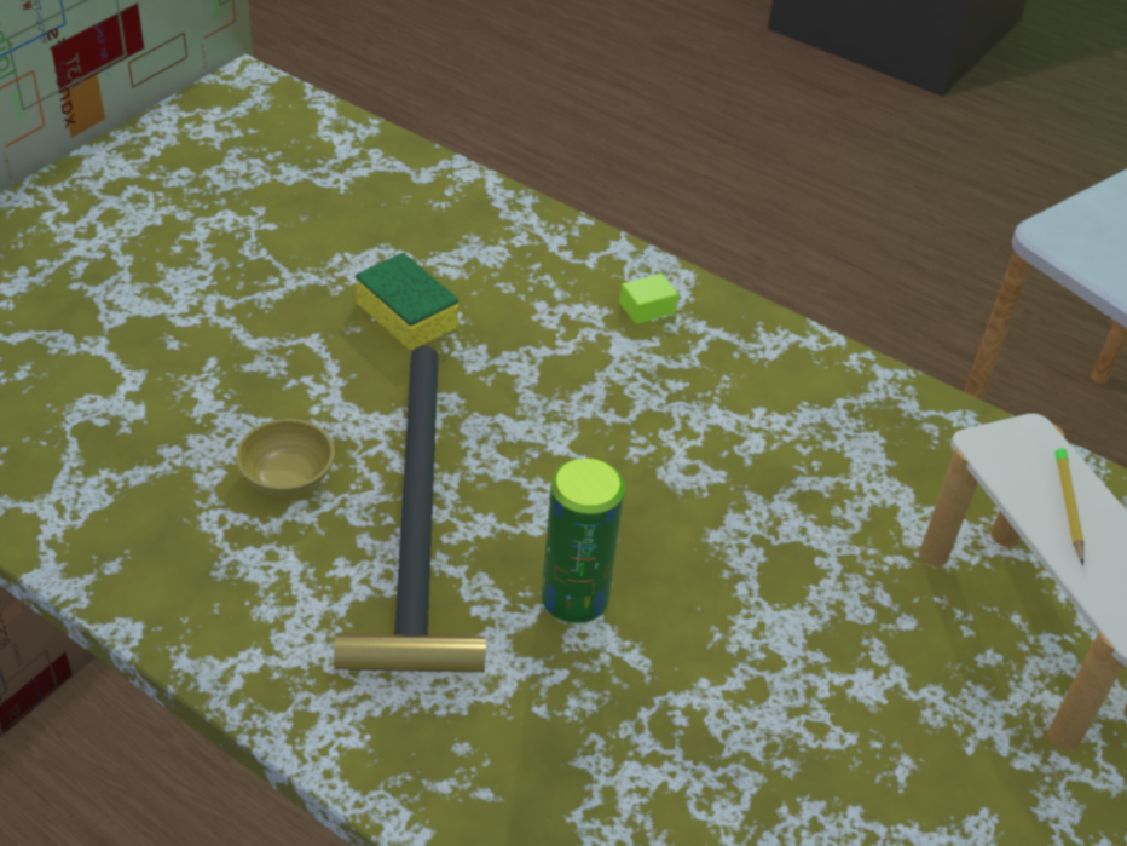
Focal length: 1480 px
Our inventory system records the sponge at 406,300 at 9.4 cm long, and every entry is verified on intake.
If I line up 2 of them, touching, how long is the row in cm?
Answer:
18.8
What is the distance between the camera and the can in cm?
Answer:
105.4
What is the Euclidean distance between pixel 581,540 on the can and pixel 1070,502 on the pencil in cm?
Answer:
35.2
